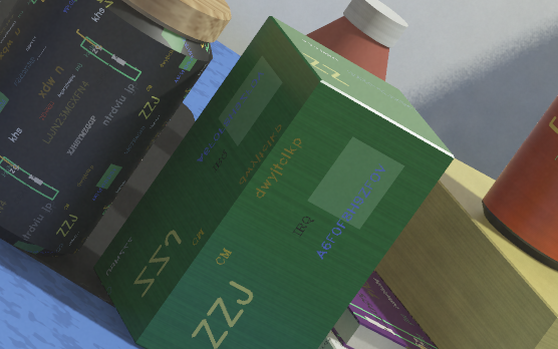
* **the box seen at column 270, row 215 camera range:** 1.3 m
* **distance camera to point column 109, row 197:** 1.3 m
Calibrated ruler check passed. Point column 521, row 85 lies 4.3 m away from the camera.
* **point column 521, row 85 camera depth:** 4.3 m
